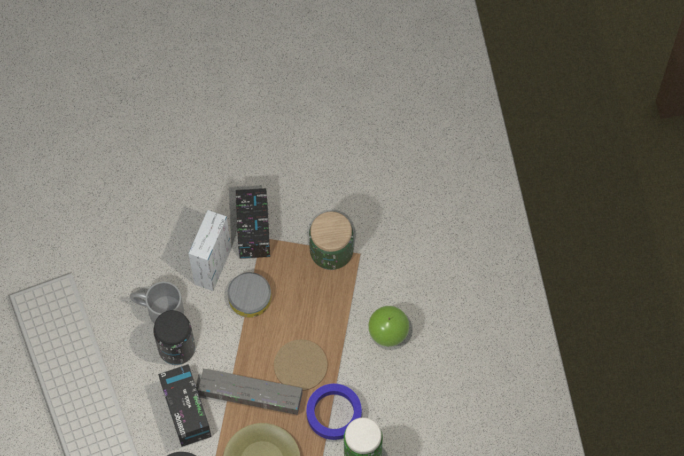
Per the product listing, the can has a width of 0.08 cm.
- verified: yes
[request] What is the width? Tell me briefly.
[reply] It looks closer to 0.08 metres, so I'd double-check that 0.08 cm.
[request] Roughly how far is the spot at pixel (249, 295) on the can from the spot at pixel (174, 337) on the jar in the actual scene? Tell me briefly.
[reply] About 0.2 metres, straight-line.
